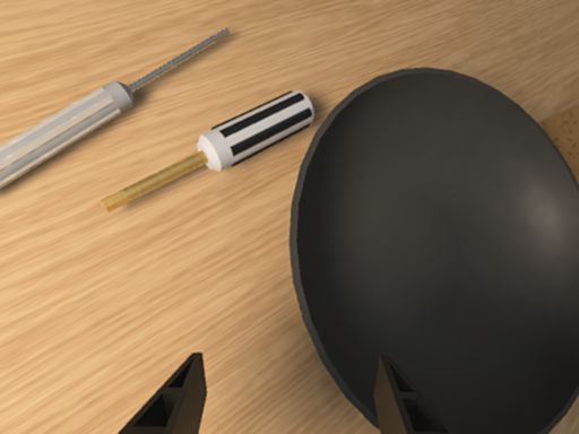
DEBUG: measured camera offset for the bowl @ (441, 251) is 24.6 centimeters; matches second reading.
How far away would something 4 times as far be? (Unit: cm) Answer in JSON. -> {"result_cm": 98.4}
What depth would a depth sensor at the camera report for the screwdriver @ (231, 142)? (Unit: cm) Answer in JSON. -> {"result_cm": 19.1}
